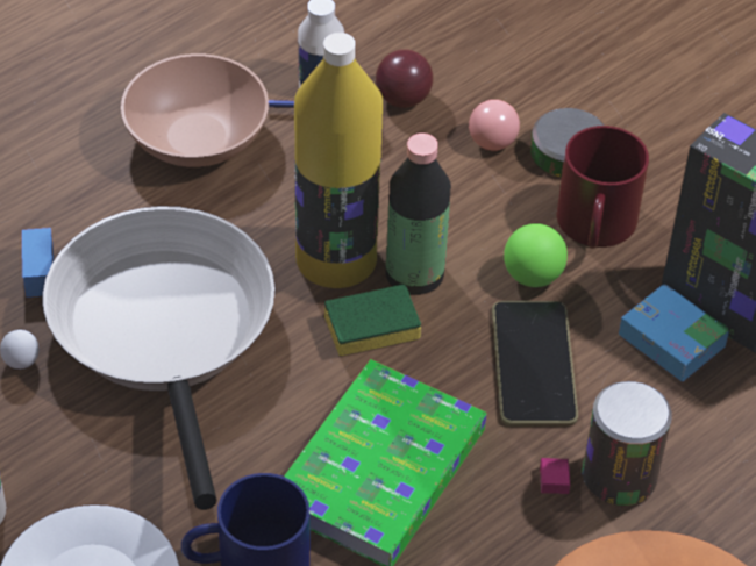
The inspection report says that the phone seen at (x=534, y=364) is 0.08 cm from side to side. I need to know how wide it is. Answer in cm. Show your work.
0.08 cm can't be right, so I'll go by the picture.
Distance from the camera ≈ 205.5 cm
Endpoints: (497, 366), (571, 360)
Apparent span = √((571 − 497)² + (366 − 360)²) = 74 px
Focal length ≈ 2000 px
Physical span = distance from the camera × apparent span / focal length = 205.5 × 74 / 2000 = 7.6 cm
